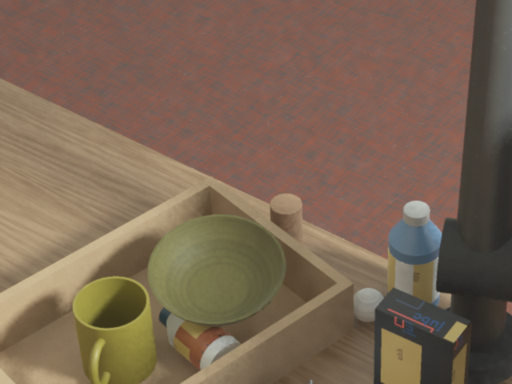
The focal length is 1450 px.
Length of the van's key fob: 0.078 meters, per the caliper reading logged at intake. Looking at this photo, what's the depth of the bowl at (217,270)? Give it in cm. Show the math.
Actual size ~ 15.5 cm
Endpoints: (148, 270), (285, 270)
Apparent size = 285 - 148 = 137 px
Depth = focal length * actual size / apparent size = 1450 * 15.5 / 137 = 164.1 cm
